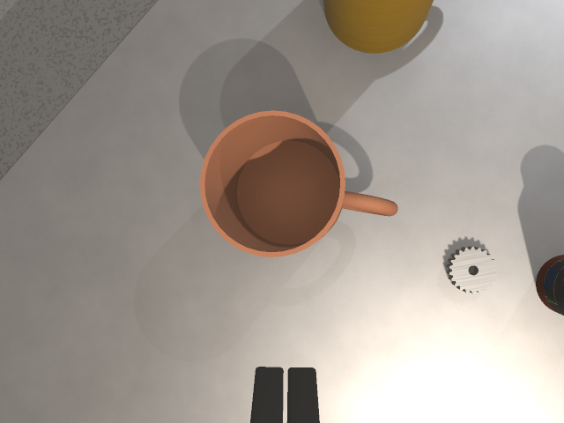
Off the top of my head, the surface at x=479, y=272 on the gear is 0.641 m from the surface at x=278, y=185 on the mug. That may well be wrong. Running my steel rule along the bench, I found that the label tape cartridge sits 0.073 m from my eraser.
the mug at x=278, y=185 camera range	0.408 m
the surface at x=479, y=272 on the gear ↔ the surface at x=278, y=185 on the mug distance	0.166 m
